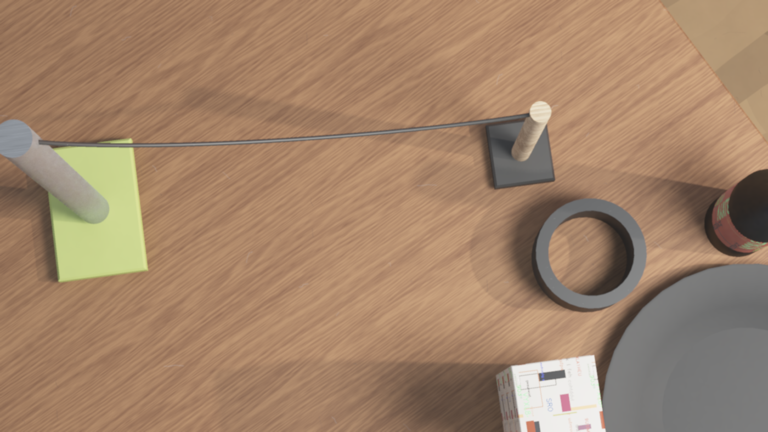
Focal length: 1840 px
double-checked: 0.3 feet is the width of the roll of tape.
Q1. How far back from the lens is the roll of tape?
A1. 5.1 feet.

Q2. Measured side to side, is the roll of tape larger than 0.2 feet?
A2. yep

